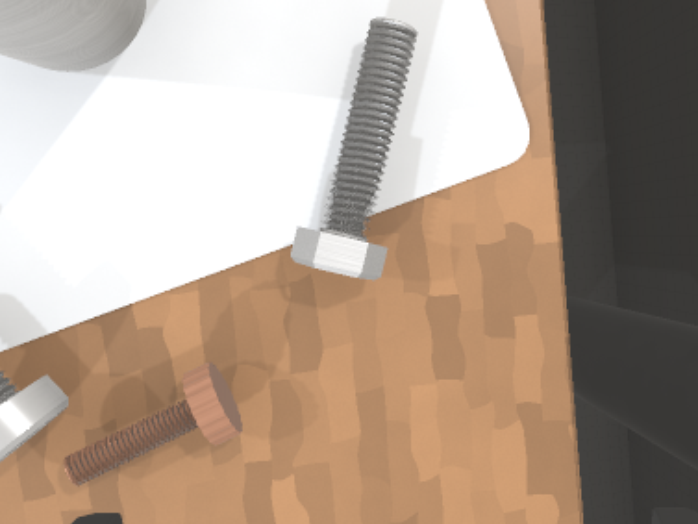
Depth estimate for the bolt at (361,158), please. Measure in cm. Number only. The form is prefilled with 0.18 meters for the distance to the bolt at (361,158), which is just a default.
23.1
